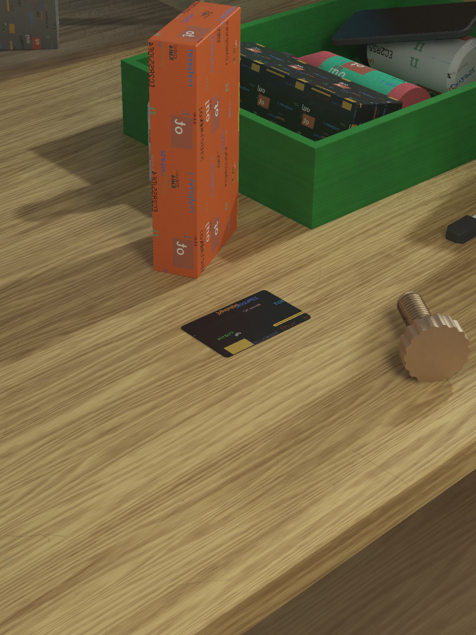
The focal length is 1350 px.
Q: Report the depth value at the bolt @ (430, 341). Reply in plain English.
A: The depth of the bolt @ (430, 341) is 0.927m.
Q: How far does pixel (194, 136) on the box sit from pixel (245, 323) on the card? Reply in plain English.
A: A string stretched from pixel (245, 323) on the card to pixel (194, 136) on the box would measure 0.144m.
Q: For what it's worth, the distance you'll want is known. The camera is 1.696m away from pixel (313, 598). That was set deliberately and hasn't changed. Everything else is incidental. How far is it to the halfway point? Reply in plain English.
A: That comes to 0.848m.
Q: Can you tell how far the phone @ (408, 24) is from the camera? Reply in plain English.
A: Relative to the camera, the phone @ (408, 24) sits at a depth of 1.339m.
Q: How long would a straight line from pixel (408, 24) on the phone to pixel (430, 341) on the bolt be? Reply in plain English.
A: The 3D distance between pixel (408, 24) on the phone and pixel (430, 341) on the bolt comes to 0.515m.
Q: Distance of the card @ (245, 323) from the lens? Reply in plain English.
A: The distance from the camera to the card @ (245, 323) is 1.01m.
